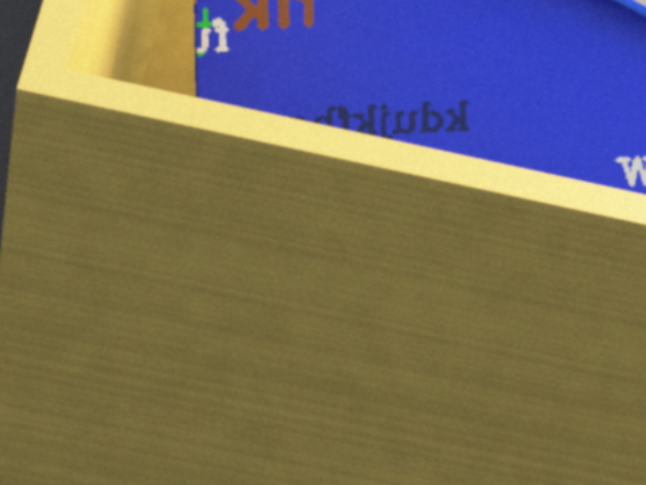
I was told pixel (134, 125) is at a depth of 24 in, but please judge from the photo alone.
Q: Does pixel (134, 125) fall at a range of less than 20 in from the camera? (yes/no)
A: yes
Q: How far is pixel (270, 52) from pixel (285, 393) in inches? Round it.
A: 4
